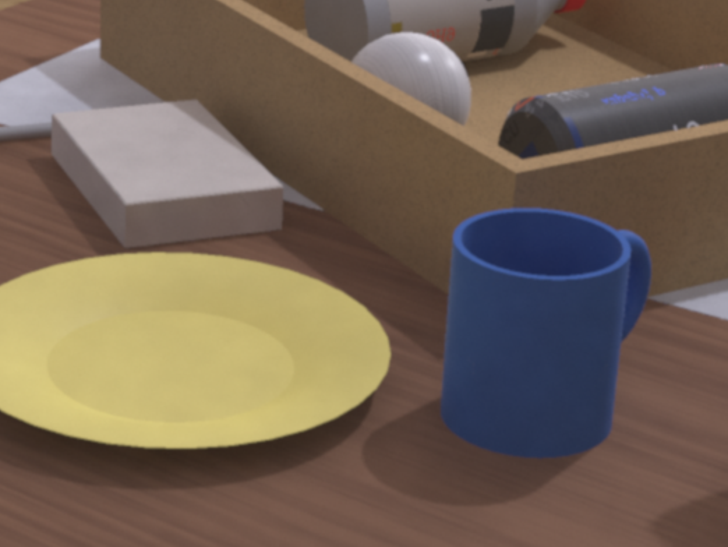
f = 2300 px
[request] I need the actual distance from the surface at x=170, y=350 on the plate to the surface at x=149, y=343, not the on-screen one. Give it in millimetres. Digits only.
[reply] 11
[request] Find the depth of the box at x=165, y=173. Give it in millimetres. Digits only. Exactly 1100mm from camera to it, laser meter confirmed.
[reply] 1100
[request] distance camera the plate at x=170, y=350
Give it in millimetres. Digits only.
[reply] 971
